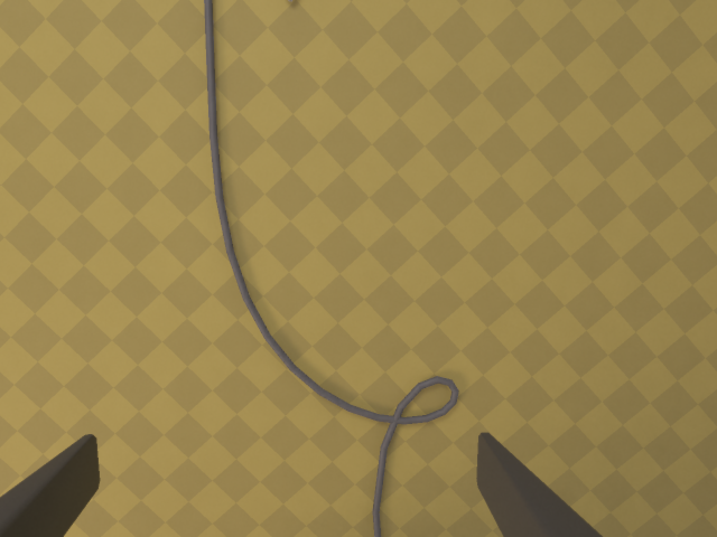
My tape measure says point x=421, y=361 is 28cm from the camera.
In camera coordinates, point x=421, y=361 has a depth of 28cm.
